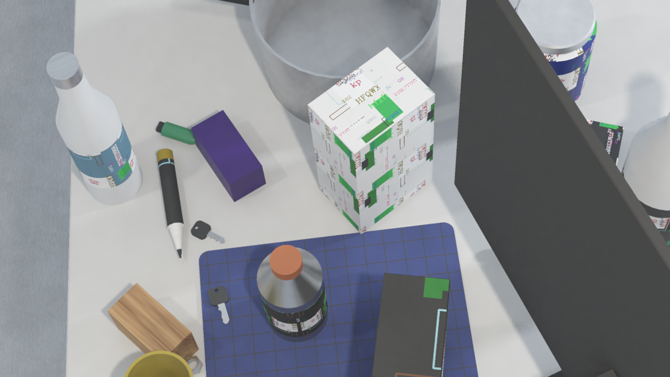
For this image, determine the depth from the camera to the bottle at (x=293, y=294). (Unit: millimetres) 1178 mm
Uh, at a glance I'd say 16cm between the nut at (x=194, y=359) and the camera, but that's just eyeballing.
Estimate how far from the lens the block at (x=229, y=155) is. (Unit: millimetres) 1324 mm
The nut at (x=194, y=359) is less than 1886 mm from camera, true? yes
